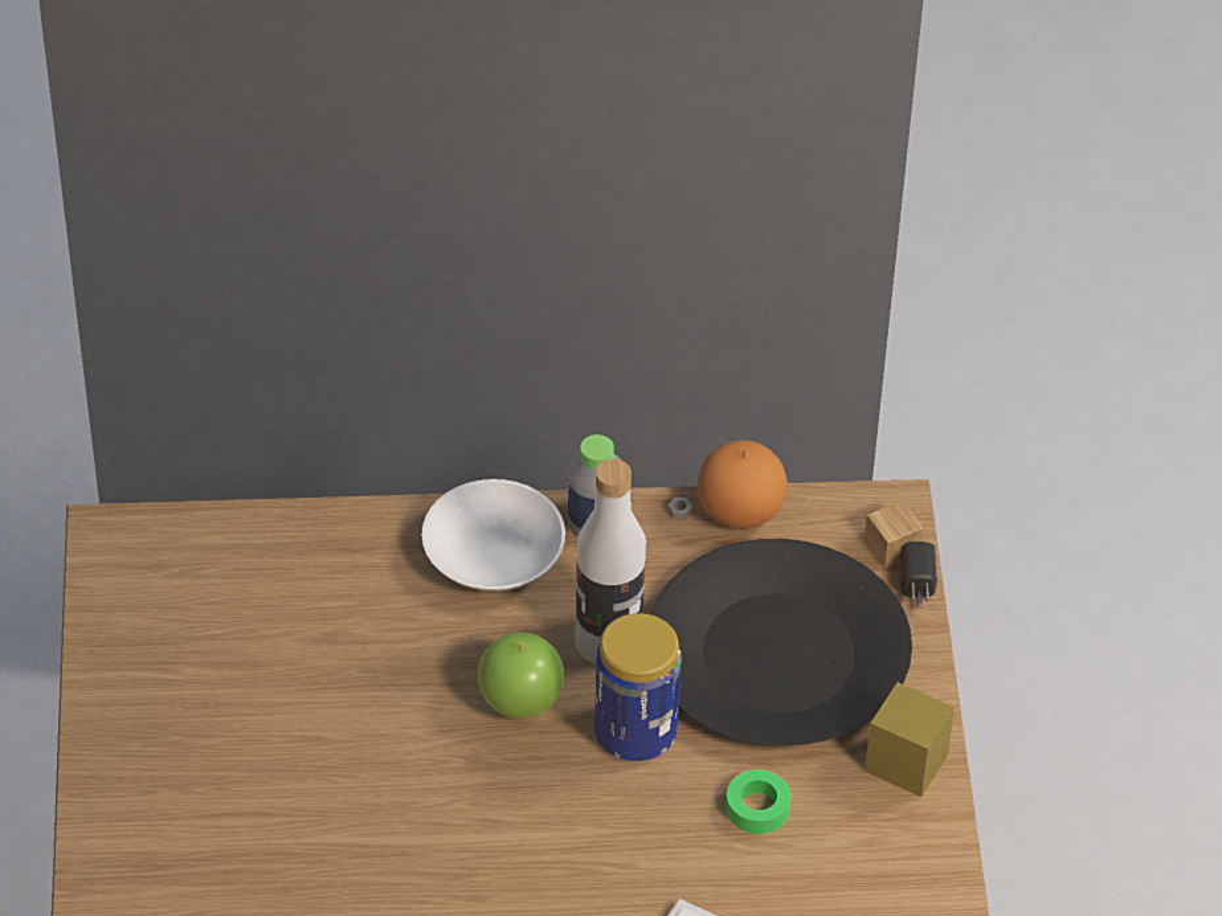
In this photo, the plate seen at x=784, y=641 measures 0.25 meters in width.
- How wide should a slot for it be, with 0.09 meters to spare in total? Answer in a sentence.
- That comes to 0.34 meters.
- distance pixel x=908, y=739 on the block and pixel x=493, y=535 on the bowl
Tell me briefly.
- 0.55 meters
